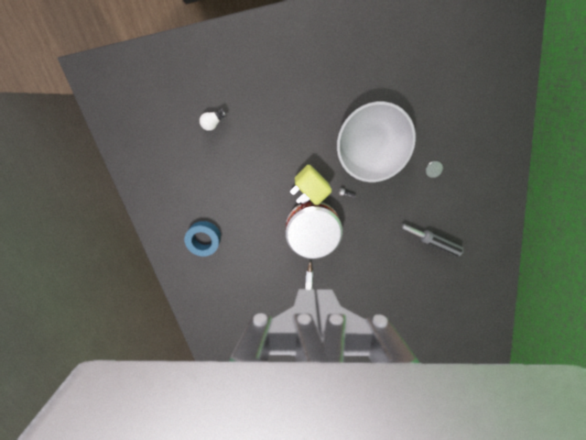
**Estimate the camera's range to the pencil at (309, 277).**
493 mm

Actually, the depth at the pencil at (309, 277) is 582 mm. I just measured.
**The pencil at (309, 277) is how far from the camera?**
582 mm

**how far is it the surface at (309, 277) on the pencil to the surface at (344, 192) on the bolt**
184 mm

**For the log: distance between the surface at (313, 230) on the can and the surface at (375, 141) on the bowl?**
183 mm

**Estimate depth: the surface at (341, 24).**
431 mm

